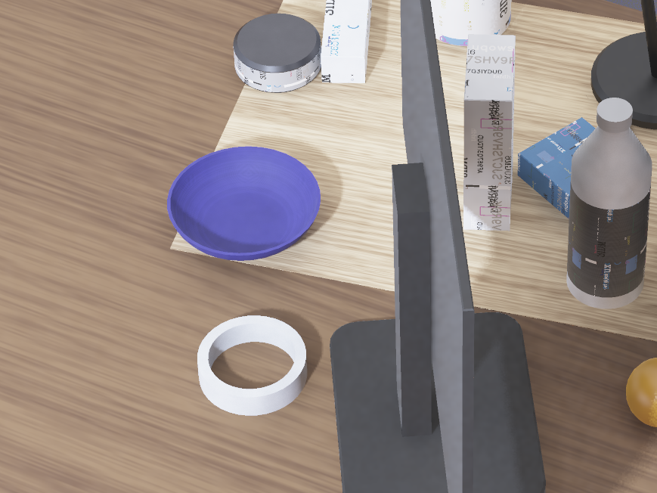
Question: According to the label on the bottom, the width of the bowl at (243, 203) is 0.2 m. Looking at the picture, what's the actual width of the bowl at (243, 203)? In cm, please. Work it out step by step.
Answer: True size ≈ 20.0 cm (from the question)
Answer: 20.0 cm
